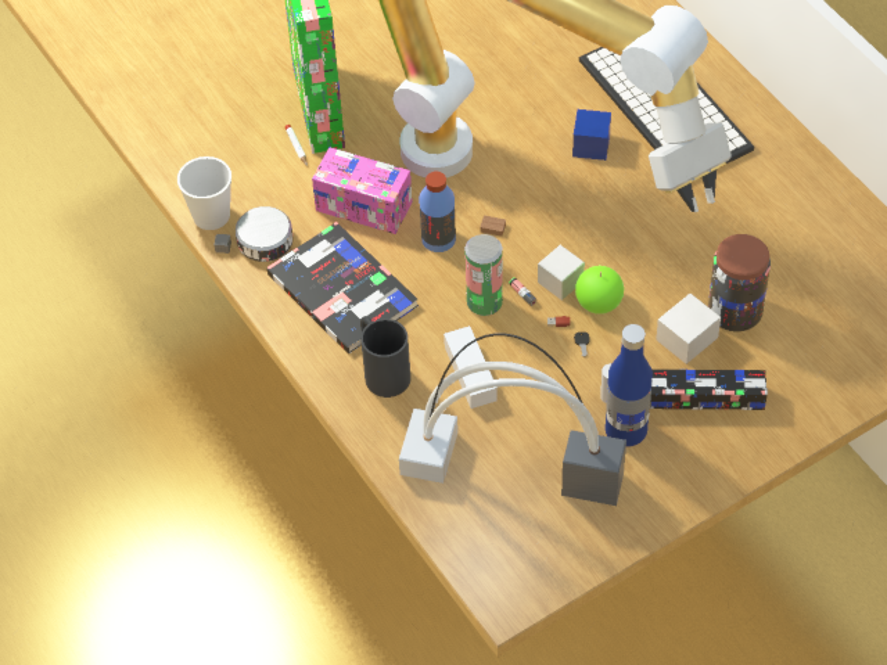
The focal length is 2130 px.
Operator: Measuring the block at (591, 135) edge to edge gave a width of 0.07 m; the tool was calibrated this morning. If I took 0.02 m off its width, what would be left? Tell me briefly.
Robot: Going by the figure you gave, it's 0.05 m.
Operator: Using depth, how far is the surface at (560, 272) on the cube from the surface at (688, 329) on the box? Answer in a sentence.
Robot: Going straight from the surface at (560, 272) on the cube to the surface at (688, 329) on the box covers 0.28 m.
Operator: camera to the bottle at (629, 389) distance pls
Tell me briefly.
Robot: The scene depth at the bottle at (629, 389) is 3.81 m.
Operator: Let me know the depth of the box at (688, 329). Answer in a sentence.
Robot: The distance from the camera to the box at (688, 329) is 4.03 m.
